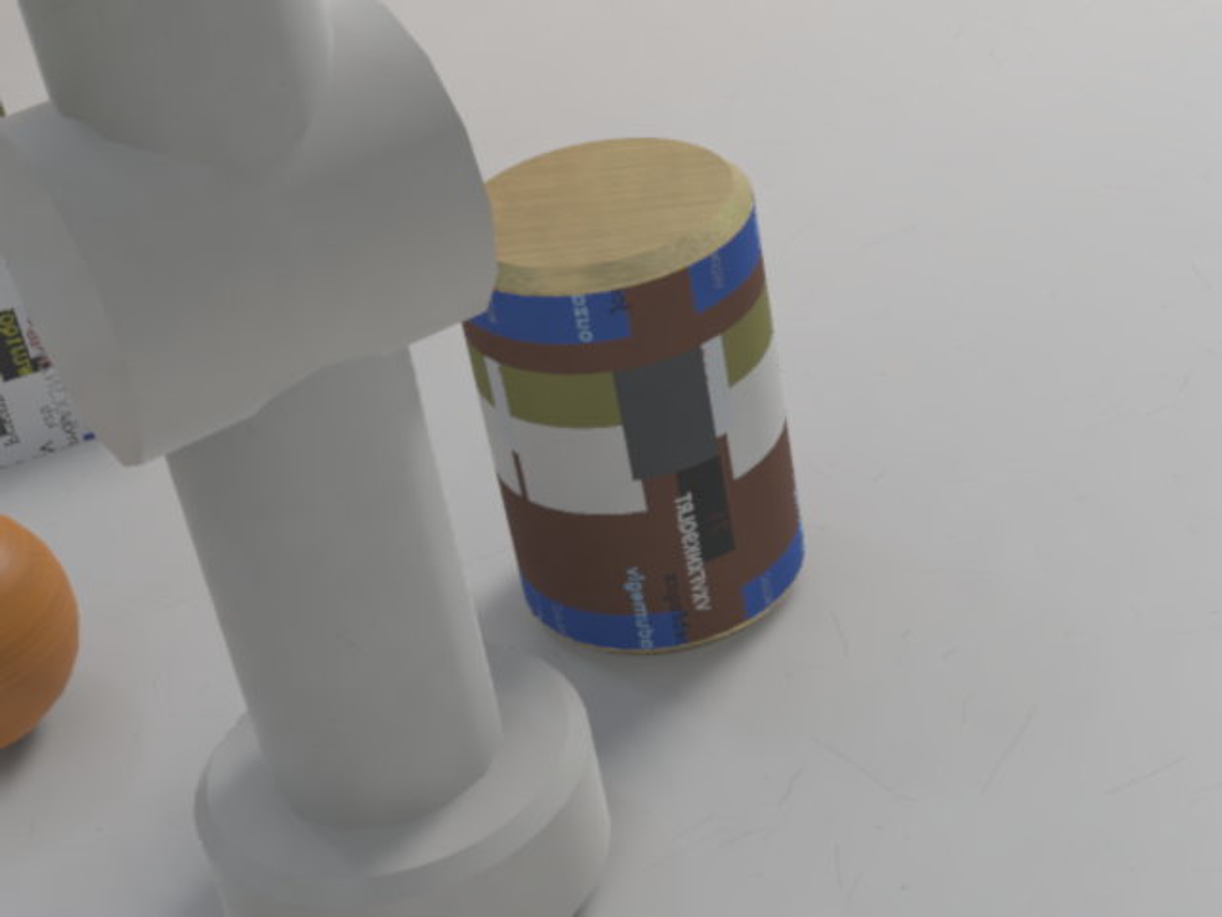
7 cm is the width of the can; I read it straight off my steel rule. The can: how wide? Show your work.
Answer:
Actual size = 7.0 cm (as stated)
There's nothing to calculate: the width is 7.0 cm.
